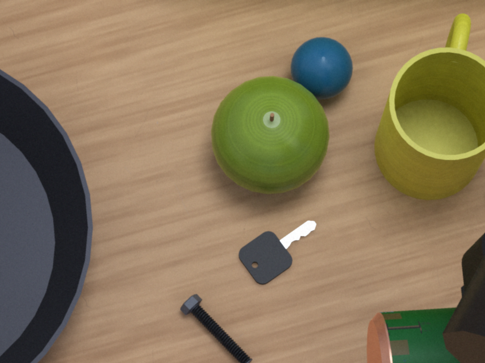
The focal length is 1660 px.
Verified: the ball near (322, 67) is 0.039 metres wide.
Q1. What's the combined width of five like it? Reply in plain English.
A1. It works out to 0.195 metres.

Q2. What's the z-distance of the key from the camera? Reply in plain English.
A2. The camera is 1.048 metres from the key.

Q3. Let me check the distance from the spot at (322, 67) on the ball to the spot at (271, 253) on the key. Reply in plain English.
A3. I get 0.122 metres.

